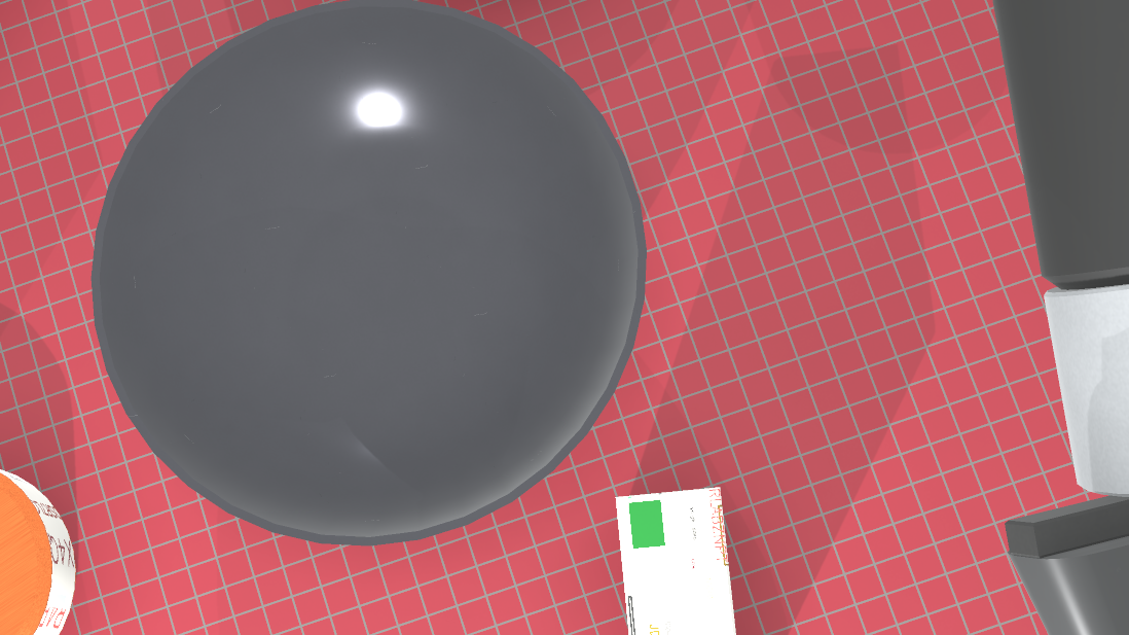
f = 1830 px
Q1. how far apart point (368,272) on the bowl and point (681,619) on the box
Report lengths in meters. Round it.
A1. 0.19 m.

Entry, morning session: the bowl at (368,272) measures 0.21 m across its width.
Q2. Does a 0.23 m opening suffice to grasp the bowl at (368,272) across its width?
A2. Yep.

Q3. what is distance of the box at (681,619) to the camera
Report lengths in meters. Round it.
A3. 0.64 m.

